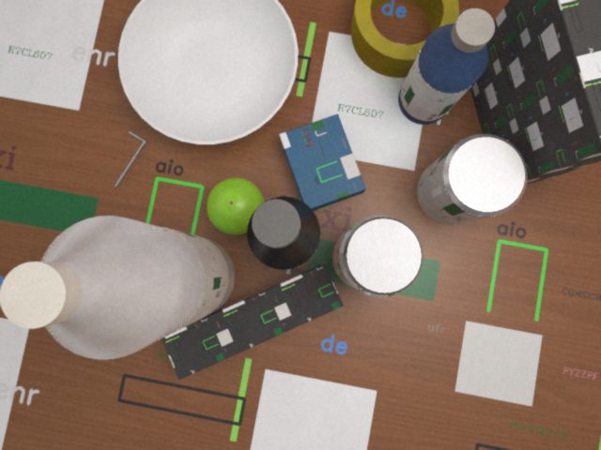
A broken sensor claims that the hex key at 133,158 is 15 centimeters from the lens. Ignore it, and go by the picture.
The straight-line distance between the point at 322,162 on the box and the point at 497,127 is 18.3 centimeters.
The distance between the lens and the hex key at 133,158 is 53.4 centimeters.
